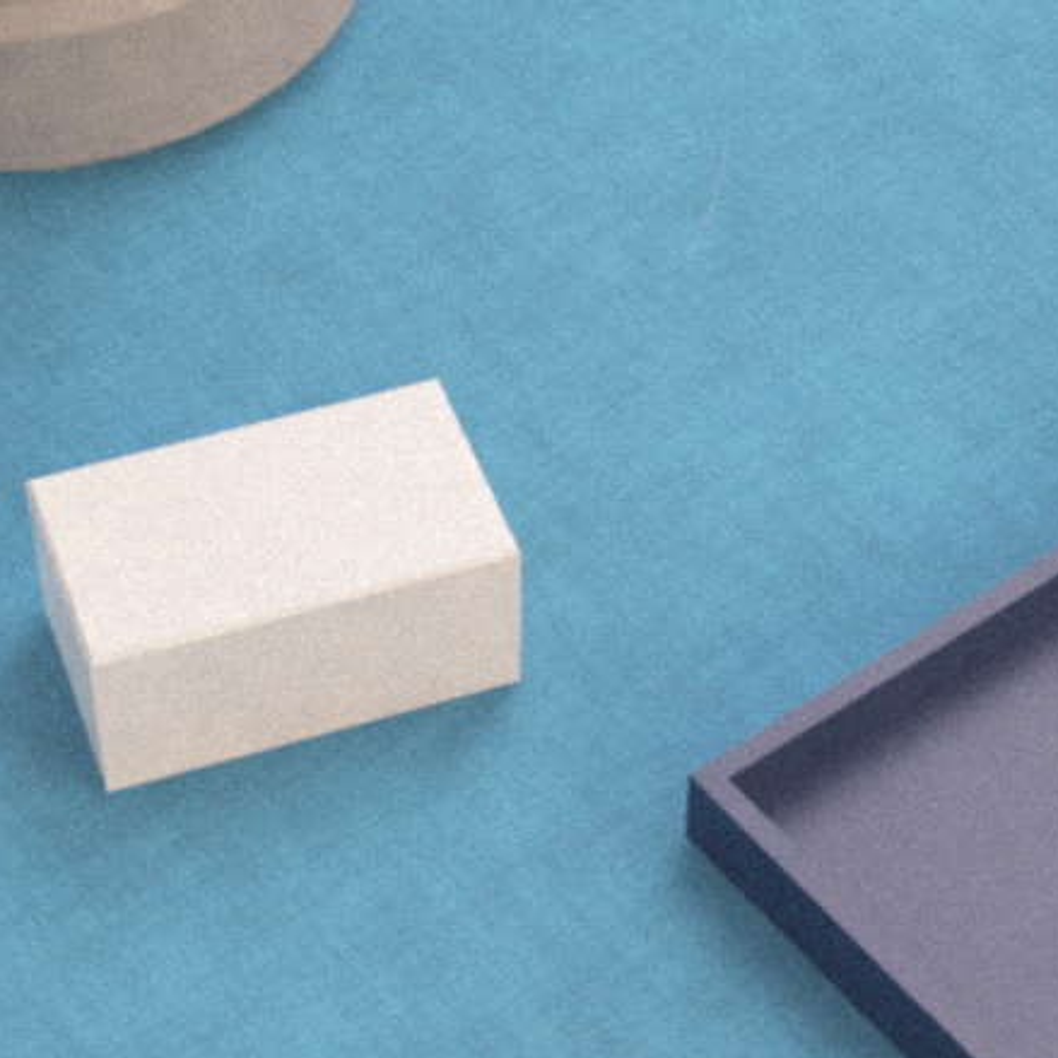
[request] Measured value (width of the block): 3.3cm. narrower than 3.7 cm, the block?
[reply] yes
